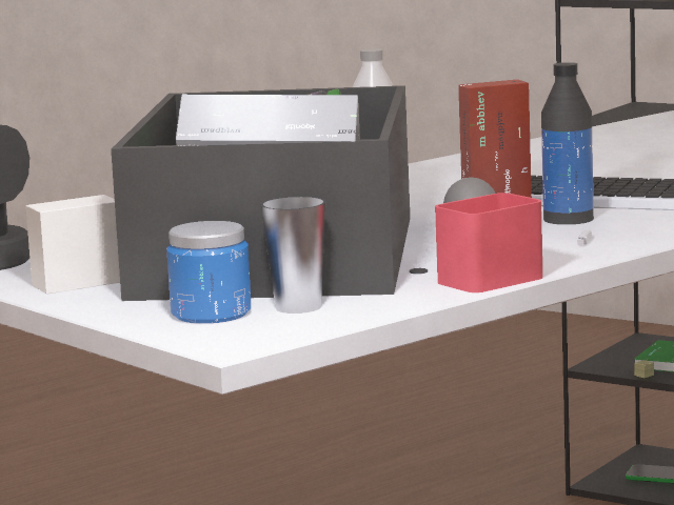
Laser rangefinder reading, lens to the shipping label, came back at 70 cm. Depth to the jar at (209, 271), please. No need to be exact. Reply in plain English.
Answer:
The camera sees the jar at (209, 271) at a depth of 217 cm.
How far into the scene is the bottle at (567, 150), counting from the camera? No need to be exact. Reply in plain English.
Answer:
The camera sees the bottle at (567, 150) at a depth of 257 cm.
